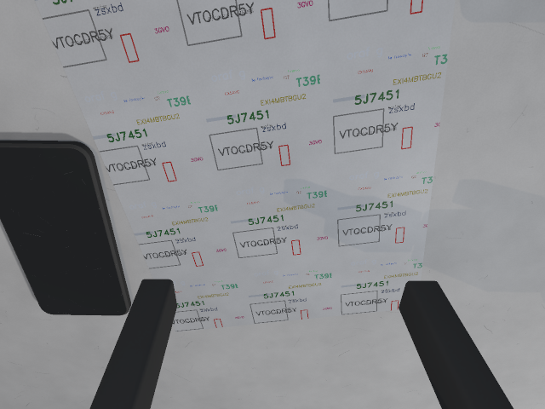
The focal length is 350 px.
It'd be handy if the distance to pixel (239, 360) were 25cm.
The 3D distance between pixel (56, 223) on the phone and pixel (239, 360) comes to 20.5cm.
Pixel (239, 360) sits 33.7cm from the camera.
